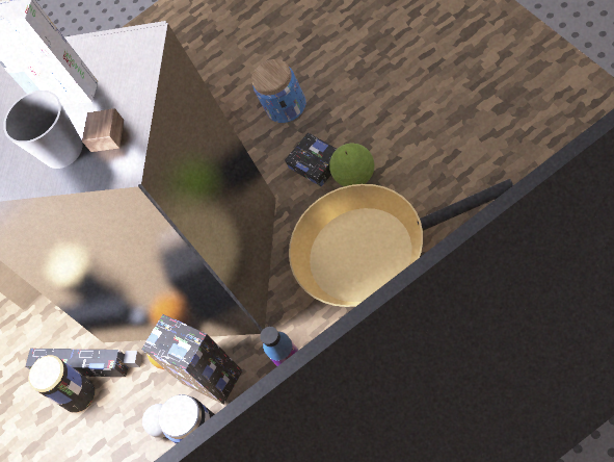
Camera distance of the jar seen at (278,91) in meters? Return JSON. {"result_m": 1.77}
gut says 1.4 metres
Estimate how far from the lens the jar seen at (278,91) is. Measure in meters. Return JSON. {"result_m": 1.77}
